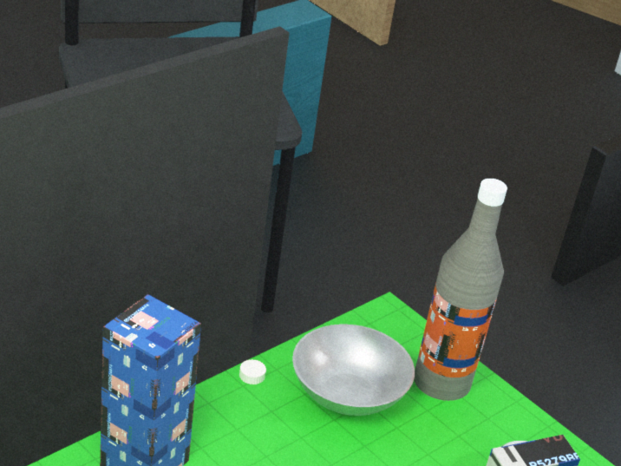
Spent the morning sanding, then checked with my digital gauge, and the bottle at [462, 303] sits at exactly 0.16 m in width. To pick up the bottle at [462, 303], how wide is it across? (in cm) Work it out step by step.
Actual size = 16.0 cm, as given
No estimate is needed, so the answer is 16.0 cm.
